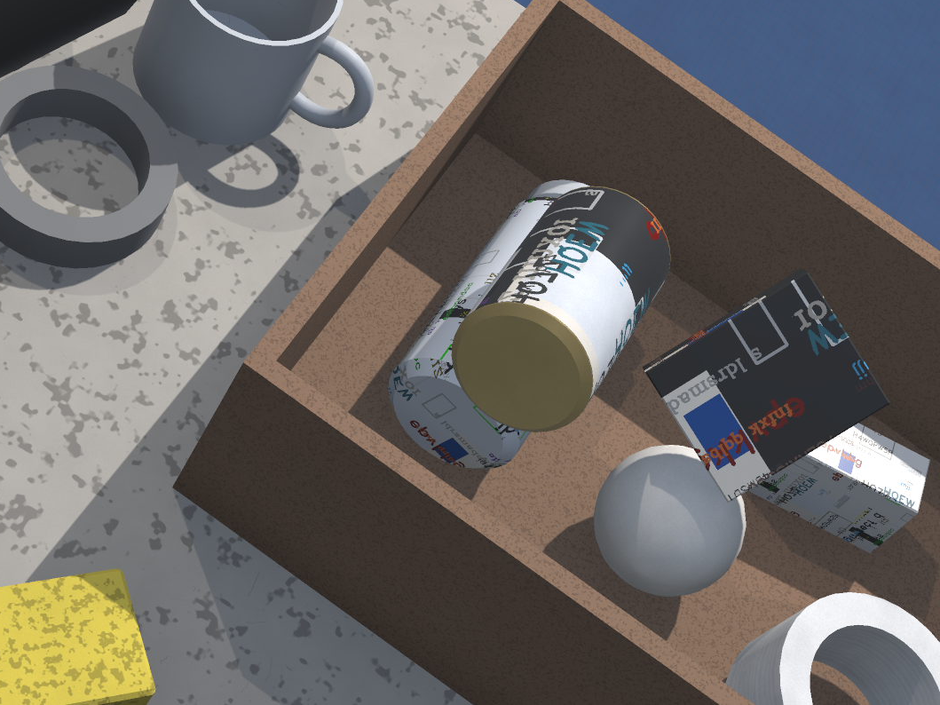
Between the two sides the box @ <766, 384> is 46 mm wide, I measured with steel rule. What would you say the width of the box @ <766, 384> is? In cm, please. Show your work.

Physical size ≈ 4.6 cm (as stated)
So the width is 4.6 cm.
